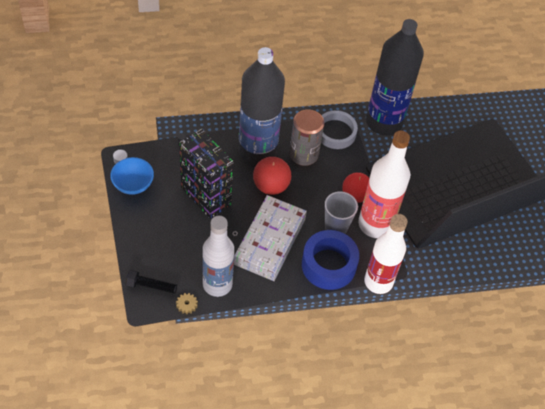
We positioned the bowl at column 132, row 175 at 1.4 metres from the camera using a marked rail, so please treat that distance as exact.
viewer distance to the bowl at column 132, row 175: 1.4 metres.
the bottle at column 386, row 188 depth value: 1.3 metres.
